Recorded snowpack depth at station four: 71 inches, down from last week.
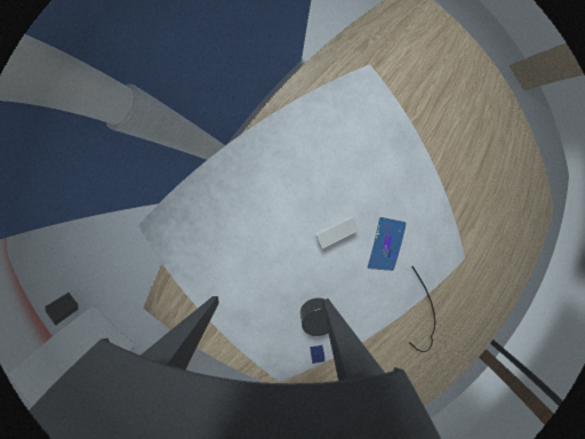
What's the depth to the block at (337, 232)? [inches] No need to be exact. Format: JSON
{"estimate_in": 11}

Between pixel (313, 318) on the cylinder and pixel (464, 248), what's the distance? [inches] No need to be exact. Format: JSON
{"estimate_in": 14}

